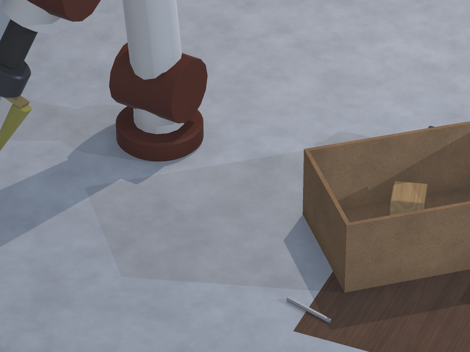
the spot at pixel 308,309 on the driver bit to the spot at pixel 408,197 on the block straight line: 0.9 feet.
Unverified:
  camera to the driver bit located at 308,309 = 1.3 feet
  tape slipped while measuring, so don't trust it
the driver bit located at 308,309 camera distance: 10.7 feet.
